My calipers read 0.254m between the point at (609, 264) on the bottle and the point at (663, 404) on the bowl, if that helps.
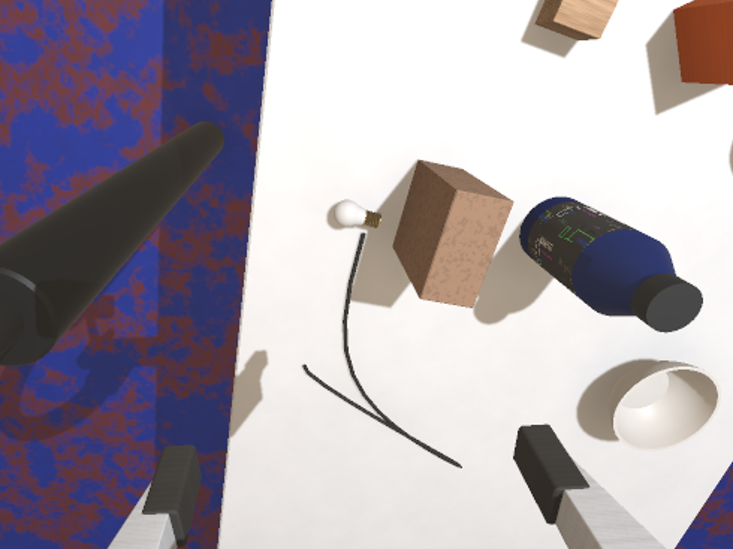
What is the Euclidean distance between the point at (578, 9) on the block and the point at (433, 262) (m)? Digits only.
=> 0.177
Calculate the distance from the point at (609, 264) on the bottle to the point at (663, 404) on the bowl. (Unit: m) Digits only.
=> 0.254
